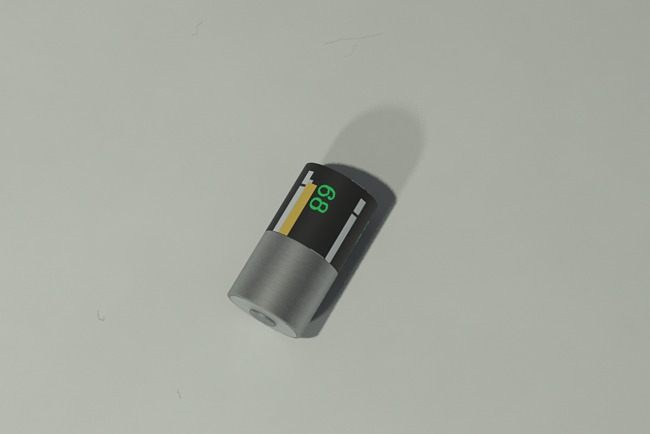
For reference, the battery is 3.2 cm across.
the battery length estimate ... 6.4 cm
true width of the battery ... 3.2 cm
